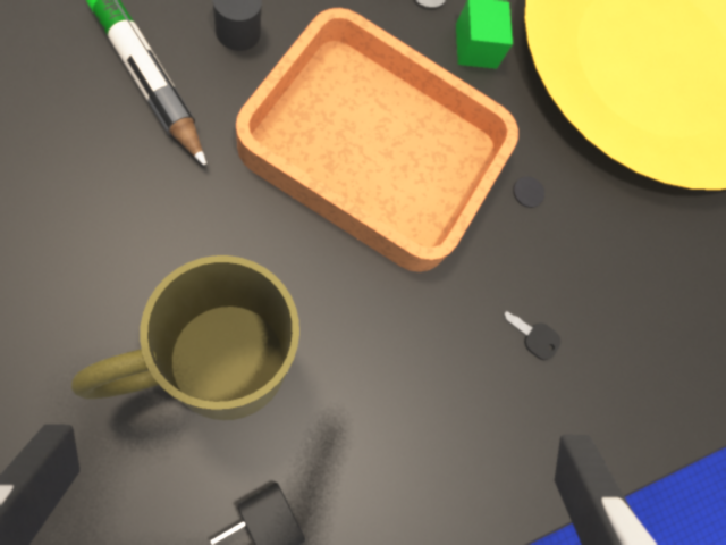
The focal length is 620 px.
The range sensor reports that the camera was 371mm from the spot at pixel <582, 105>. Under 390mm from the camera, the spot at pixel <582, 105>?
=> Yes.
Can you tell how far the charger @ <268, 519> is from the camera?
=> The camera is 270mm from the charger @ <268, 519>.
